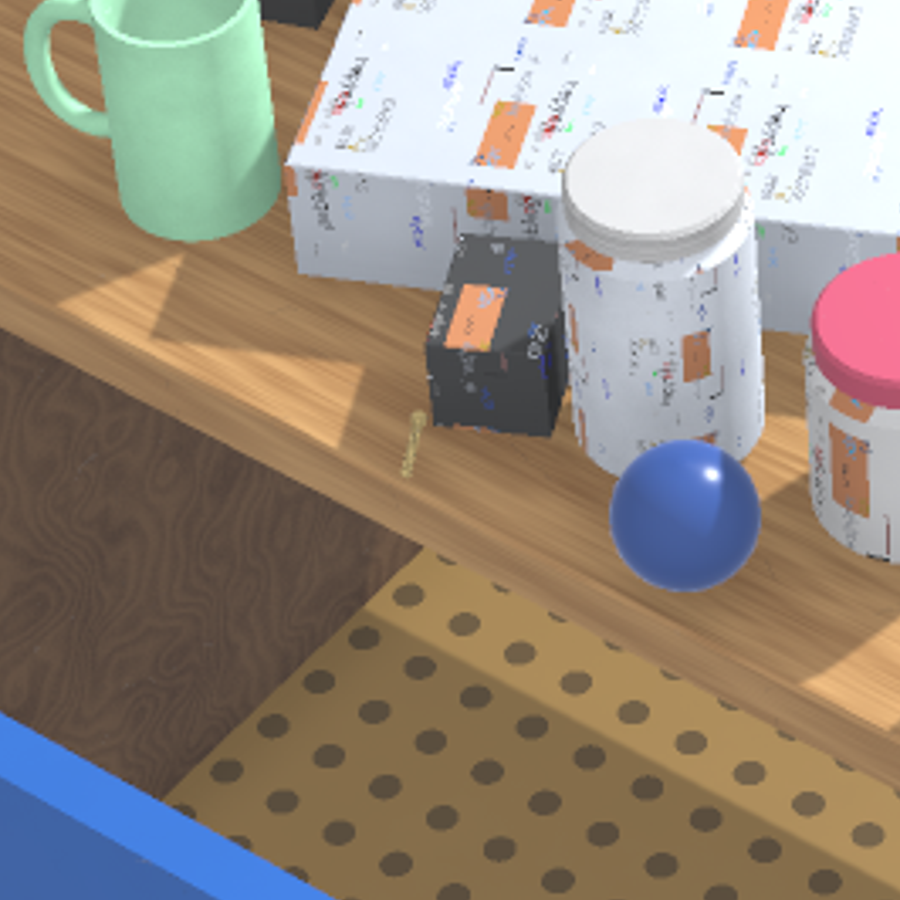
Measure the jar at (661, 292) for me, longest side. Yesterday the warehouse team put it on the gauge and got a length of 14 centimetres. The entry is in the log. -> 14 centimetres
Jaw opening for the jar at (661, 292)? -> 8 centimetres
